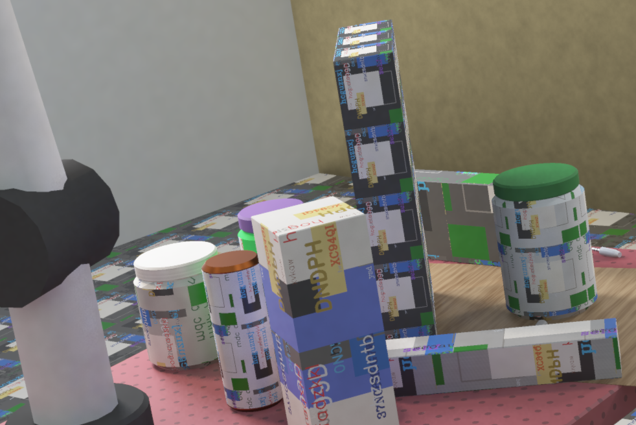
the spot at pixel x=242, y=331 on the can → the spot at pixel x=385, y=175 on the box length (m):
0.19
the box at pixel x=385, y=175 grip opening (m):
0.05
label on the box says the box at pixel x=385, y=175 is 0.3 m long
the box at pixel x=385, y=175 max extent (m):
0.3
